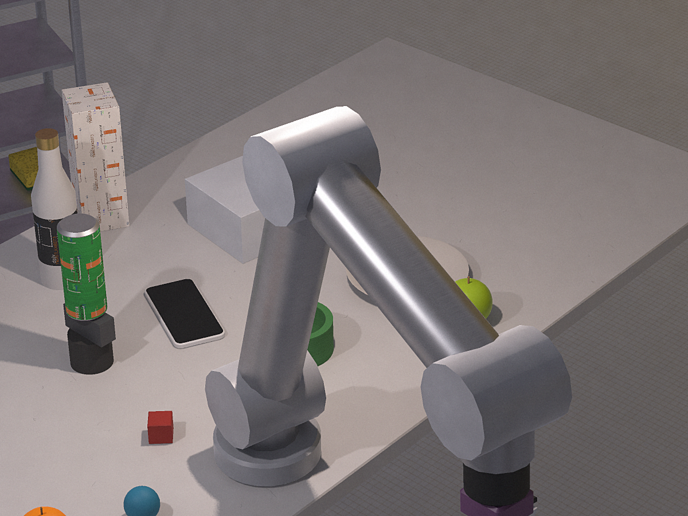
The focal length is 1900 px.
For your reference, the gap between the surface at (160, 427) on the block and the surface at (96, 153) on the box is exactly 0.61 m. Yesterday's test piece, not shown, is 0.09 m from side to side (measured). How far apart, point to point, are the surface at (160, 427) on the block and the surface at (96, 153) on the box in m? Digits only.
0.61

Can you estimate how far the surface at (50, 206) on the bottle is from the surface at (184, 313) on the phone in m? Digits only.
0.27

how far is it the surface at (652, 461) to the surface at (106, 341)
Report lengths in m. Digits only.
1.53

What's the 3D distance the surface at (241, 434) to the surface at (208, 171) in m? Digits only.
0.72

